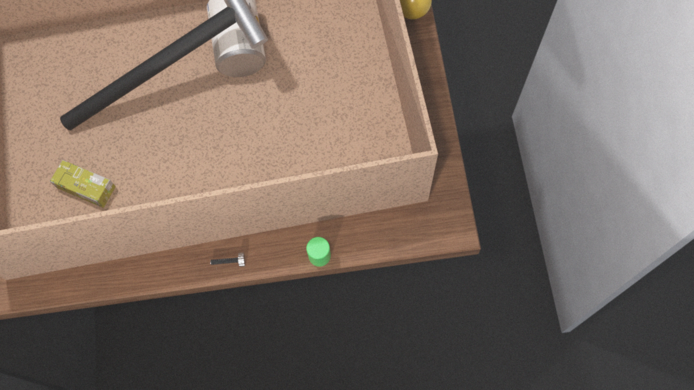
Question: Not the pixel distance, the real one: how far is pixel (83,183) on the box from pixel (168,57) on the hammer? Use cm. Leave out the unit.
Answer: 21.5

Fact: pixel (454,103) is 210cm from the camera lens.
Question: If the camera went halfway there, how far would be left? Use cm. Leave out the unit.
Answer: 105

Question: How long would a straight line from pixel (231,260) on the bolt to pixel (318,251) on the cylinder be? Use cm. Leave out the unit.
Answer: 12.4

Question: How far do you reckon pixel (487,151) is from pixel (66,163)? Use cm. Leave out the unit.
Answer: 120.4

